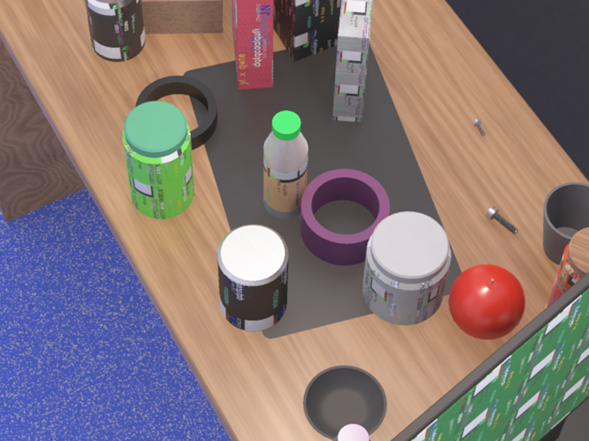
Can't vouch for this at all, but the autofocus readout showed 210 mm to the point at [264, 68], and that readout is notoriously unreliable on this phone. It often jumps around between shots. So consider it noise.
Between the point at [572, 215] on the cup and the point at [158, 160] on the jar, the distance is 470 mm.
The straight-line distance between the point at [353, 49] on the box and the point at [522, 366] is 581 mm.
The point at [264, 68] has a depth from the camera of 1740 mm.
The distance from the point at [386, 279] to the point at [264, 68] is 344 mm.
